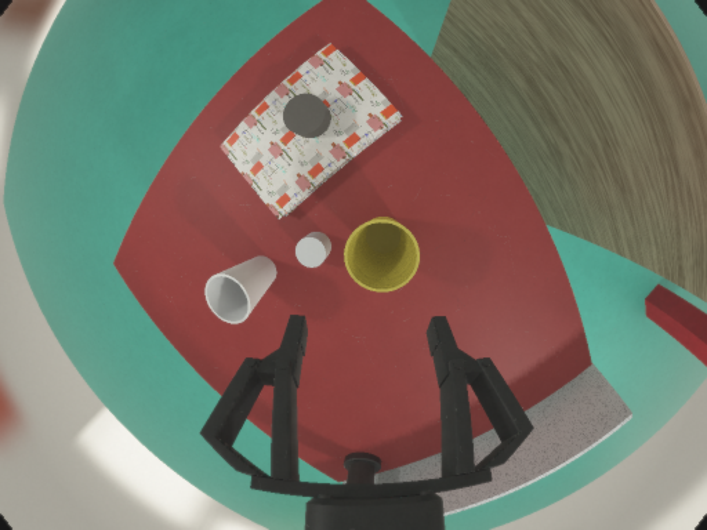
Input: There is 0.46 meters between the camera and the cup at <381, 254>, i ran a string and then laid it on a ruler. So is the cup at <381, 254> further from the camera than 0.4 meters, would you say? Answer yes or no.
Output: yes
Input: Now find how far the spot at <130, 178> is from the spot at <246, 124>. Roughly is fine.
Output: The distance from the spot at <246, 124> to the spot at <130, 178> is 1.92 meters.
